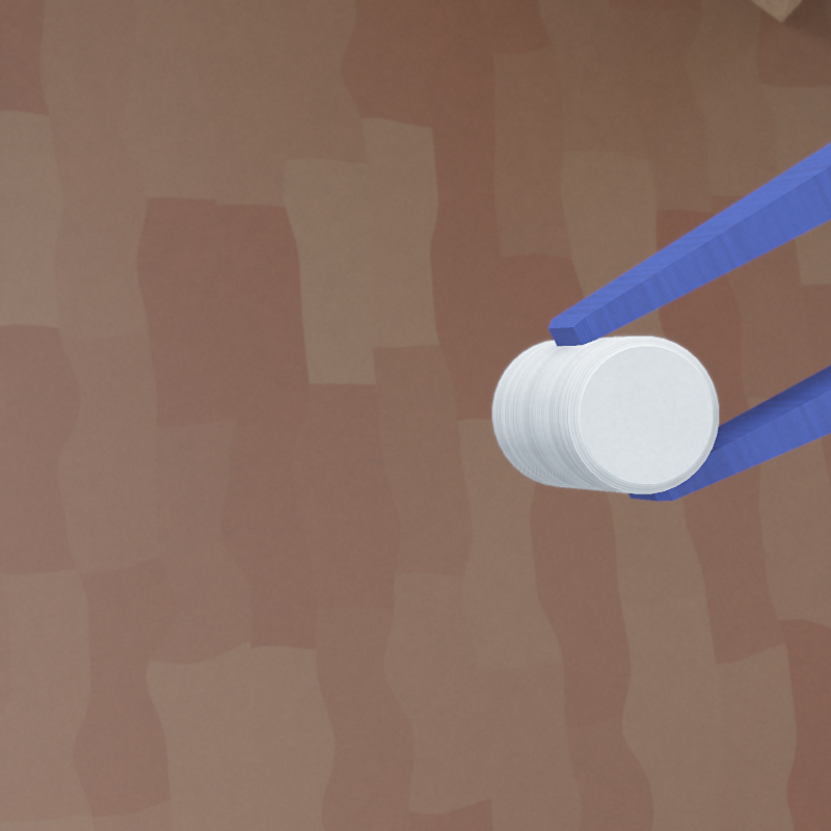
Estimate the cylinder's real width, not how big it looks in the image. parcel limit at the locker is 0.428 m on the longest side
0.019 m

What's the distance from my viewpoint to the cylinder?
0.475 m

